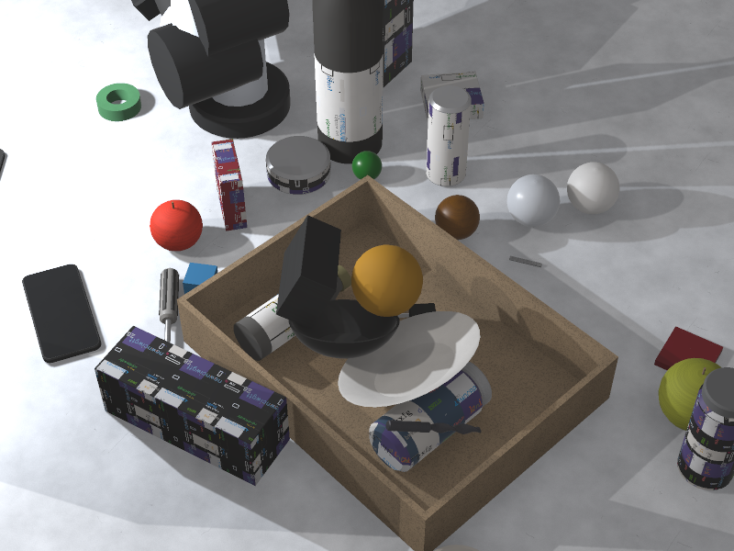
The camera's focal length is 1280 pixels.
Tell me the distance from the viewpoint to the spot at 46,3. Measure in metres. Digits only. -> 1.97
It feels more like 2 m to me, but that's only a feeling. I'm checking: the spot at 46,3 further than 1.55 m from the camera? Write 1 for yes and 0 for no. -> 1
